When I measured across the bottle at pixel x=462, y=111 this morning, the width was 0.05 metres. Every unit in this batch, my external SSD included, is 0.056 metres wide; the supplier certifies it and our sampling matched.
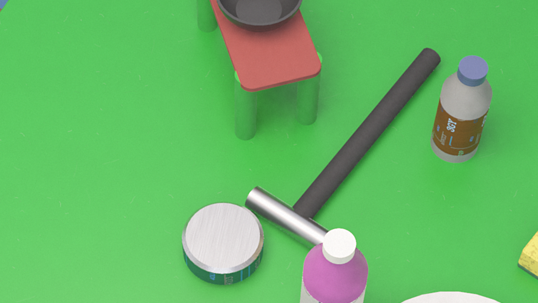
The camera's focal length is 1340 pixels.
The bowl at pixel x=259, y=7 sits 1.39 metres from the camera.
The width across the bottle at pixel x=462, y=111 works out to 0.05 metres.
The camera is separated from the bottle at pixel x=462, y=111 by 1.34 metres.
